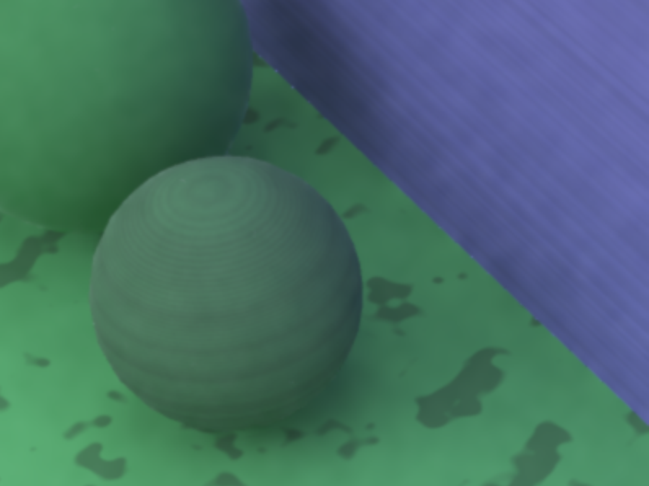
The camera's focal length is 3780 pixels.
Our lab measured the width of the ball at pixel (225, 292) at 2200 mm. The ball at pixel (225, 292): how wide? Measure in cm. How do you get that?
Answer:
2200 mm can't be right, so I'll go by the picture.
Depth ≈ 58.2 cm
Opposite edges: (105, 233), (347, 354)
Size in pixels = sqrt((347 - 105)^2 + (354 - 233)^2) = 271 px
Actual size = depth * size in pixels / focal length = 58.2 * 271 / 3780 = 4.2 cm
